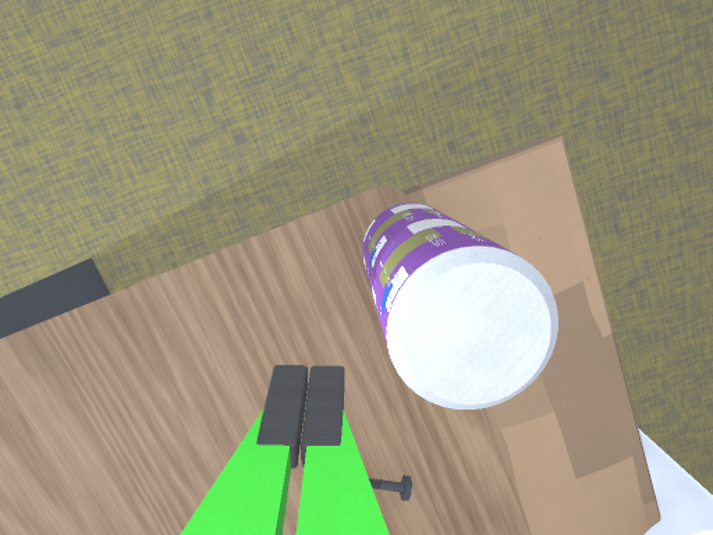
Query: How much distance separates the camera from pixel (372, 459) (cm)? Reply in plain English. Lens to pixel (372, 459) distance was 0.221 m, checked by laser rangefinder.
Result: In camera coordinates, pixel (372, 459) has a depth of 22.1 cm.
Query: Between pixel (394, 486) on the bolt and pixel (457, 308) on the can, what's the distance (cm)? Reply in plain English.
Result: The vector from pixel (394, 486) on the bolt to pixel (457, 308) on the can has a length of 14.4 cm.
